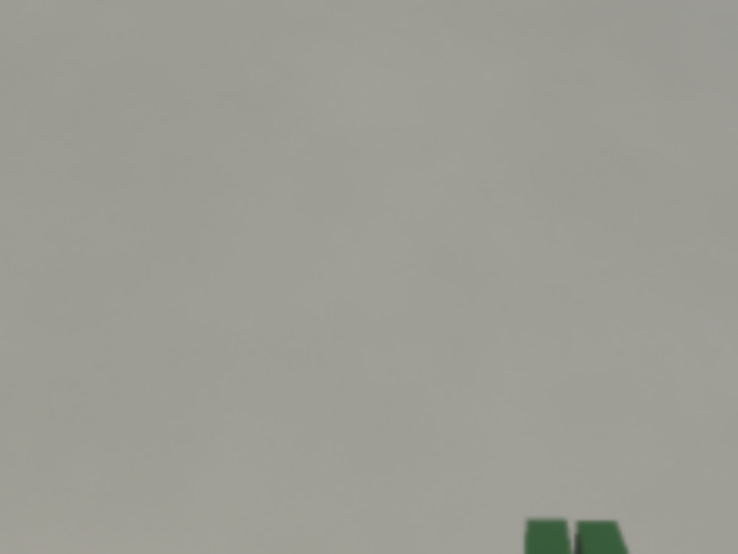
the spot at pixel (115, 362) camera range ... 176 mm
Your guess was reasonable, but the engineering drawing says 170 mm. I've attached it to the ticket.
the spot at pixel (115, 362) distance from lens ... 170 mm
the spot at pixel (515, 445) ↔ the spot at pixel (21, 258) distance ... 82 mm
